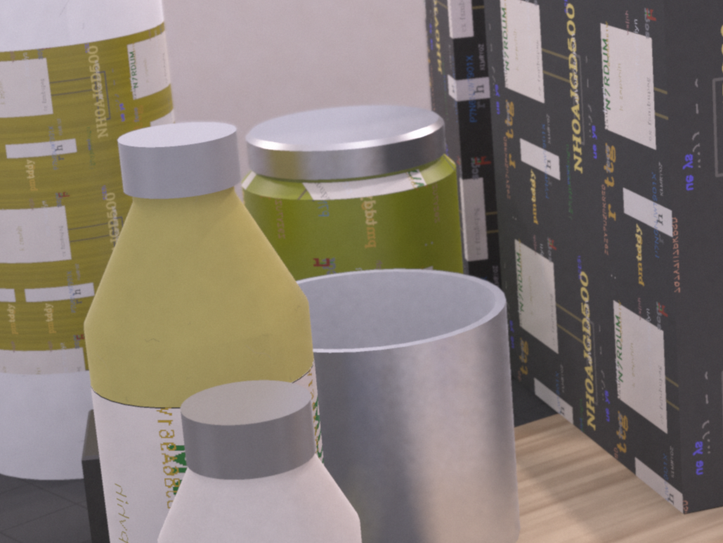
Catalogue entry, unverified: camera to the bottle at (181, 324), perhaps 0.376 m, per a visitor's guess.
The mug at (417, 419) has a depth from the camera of 0.56 m.
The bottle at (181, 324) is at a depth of 0.468 m.
